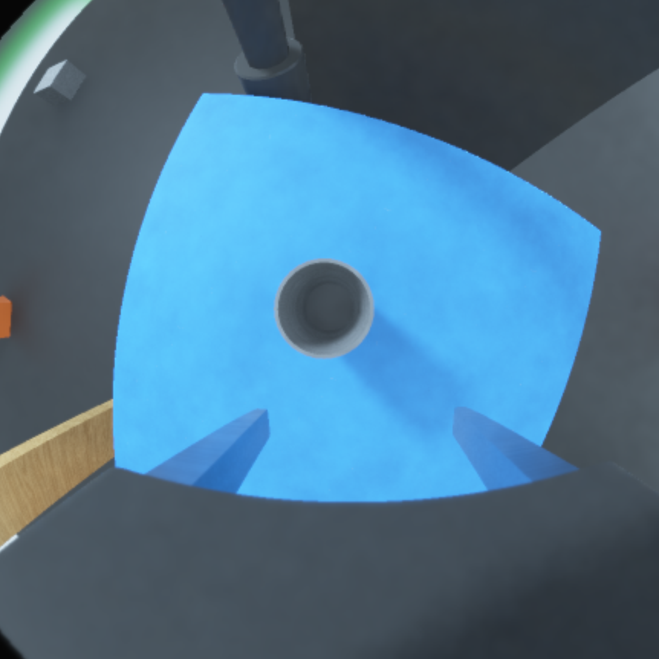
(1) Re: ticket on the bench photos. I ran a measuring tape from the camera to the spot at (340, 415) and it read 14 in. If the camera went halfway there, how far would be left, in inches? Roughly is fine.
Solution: 7 in
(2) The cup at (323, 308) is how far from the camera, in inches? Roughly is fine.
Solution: 13 in
